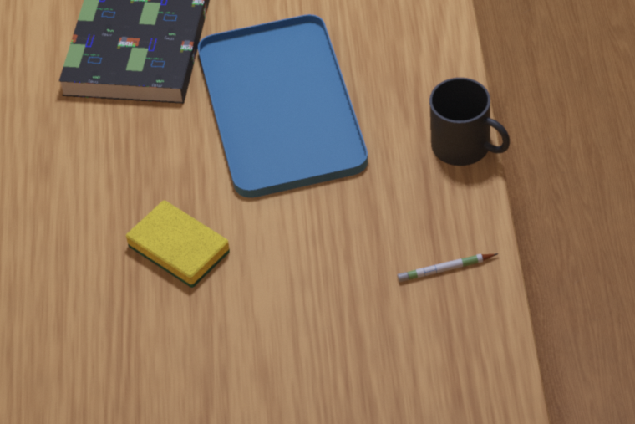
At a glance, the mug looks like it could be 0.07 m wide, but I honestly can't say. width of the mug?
0.09 m.

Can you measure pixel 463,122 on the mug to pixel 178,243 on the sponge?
0.39 m.

